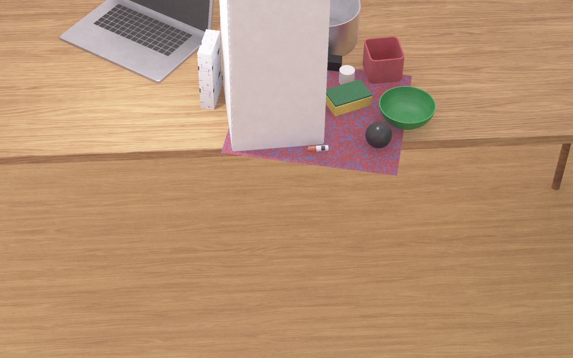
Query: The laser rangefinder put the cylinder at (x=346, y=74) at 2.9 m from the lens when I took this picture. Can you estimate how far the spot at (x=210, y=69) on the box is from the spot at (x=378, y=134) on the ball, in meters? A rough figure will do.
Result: Around 0.5 m.
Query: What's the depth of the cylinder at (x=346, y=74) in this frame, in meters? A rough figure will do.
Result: 2.9 m.
